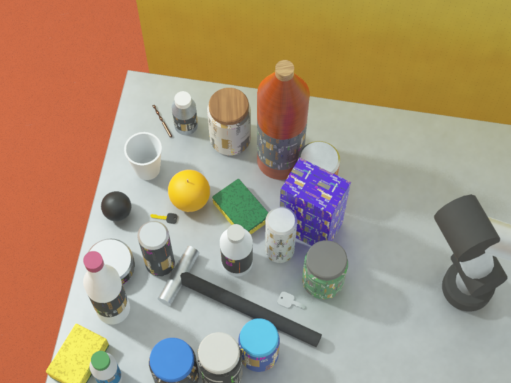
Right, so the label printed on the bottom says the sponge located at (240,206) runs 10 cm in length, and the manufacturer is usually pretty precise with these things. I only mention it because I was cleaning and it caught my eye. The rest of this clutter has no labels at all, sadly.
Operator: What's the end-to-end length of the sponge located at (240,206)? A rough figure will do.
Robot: 10 cm.
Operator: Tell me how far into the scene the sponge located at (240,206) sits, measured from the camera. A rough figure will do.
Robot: Depth: 174 cm.
